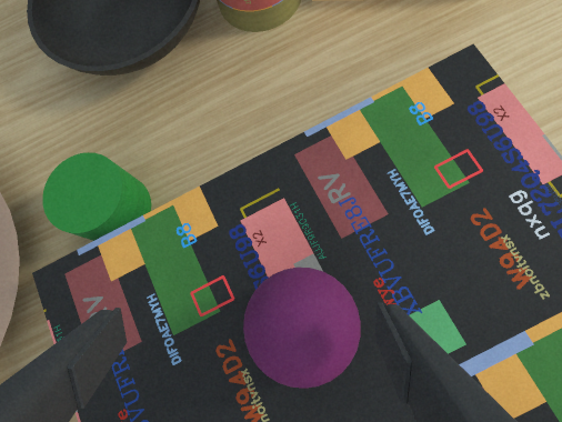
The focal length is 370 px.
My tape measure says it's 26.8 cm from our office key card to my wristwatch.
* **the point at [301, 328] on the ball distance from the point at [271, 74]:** 15.2 cm
